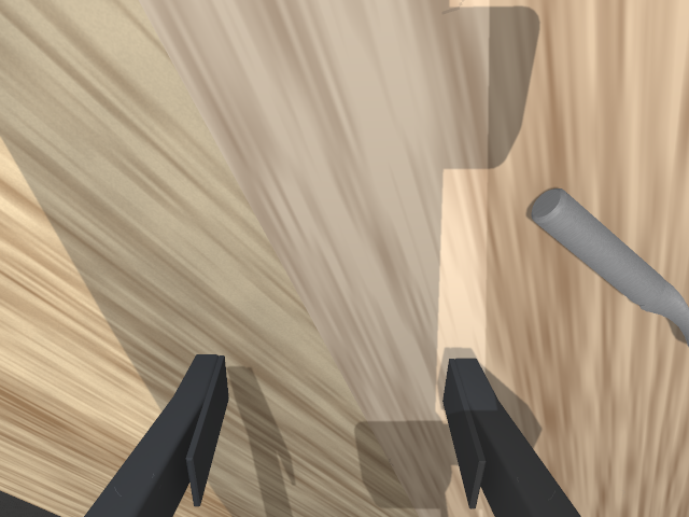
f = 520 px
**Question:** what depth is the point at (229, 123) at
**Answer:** Approximately 128 millimeters.

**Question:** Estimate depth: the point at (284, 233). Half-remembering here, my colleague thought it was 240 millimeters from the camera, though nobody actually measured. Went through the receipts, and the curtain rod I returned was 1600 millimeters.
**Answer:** Somewhere near 150 millimeters.

